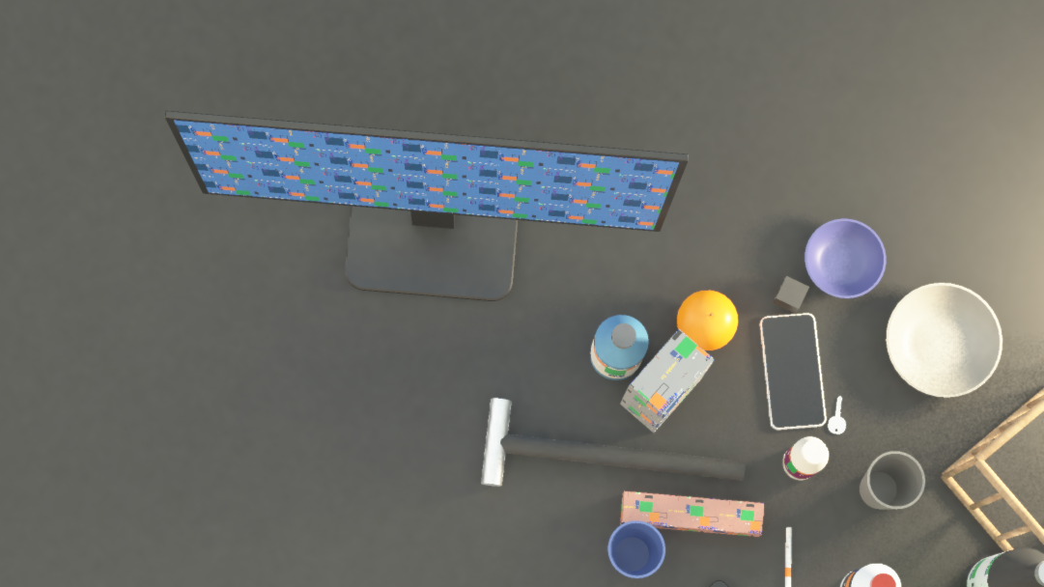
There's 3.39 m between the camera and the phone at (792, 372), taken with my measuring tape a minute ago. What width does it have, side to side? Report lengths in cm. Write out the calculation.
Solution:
Depth = 339.0 cm (given)
Edges: (765, 374), (820, 368)
Apparent size = √((820 − 765)² + (374 − 368)²) = 55 px
Focal length ≈ 2200 px
True size = depth × apparent size / focal length = 339.0 × 55 / 2200 = 8.5 cm
